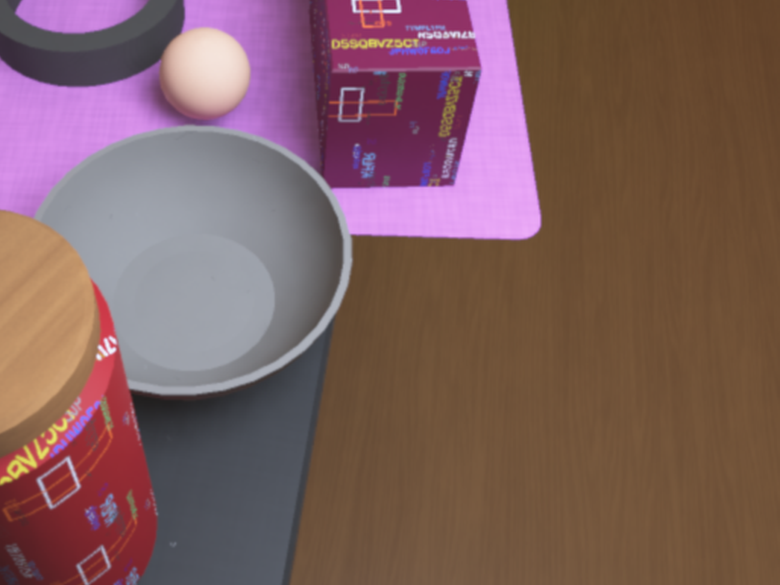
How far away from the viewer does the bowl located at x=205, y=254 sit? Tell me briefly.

43.2 centimeters, roughly.

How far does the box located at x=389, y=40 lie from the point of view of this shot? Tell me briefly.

41 centimeters from the camera.

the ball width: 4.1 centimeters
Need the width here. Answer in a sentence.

No need to estimate: it's 4.1 centimeters.

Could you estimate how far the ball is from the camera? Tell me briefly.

44.9 centimeters from the camera.

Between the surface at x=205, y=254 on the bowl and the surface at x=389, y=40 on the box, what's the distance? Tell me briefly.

11.8 centimeters

